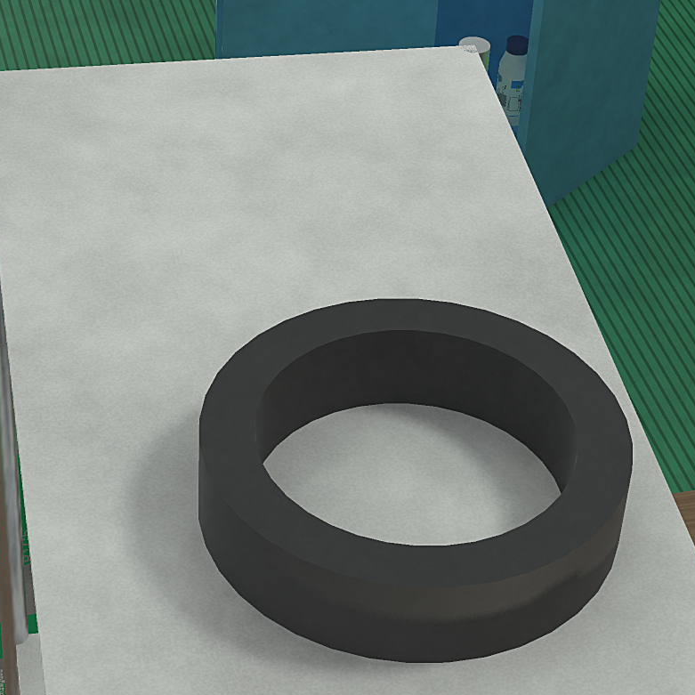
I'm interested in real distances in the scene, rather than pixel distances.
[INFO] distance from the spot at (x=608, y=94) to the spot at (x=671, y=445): 54 centimeters
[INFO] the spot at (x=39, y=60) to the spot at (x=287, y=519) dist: 257 centimeters
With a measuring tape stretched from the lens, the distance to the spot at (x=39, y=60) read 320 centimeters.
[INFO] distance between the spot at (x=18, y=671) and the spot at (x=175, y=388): 31 centimeters
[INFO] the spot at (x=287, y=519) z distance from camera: 52 centimeters
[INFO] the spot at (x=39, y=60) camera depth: 320 centimeters
